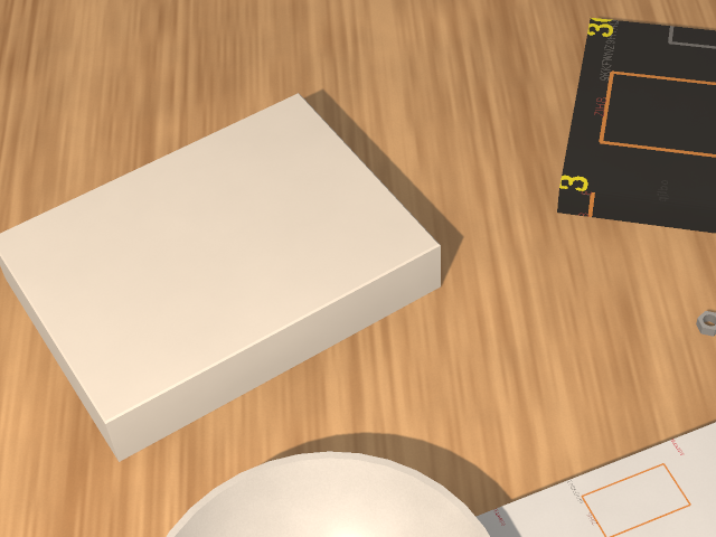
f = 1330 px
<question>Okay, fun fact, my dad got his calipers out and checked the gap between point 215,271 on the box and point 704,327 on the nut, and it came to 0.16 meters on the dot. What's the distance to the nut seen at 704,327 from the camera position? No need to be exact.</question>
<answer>0.43 meters.</answer>
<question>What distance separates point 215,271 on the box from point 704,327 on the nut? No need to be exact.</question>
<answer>0.16 meters.</answer>
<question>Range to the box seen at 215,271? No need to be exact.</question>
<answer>0.43 meters.</answer>
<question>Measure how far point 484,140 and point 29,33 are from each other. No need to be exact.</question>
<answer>0.2 meters.</answer>
